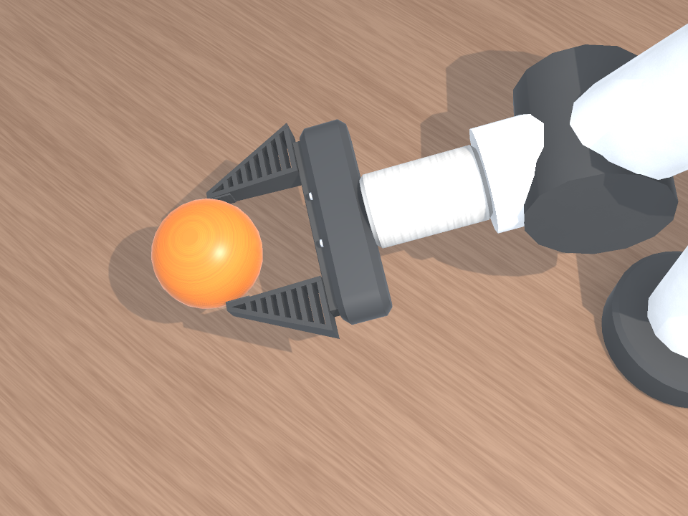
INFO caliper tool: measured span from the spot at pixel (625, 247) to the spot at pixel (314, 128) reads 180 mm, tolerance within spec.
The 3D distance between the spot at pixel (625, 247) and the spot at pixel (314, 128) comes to 180 mm.
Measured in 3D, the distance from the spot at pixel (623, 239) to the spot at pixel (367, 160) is 217 mm.
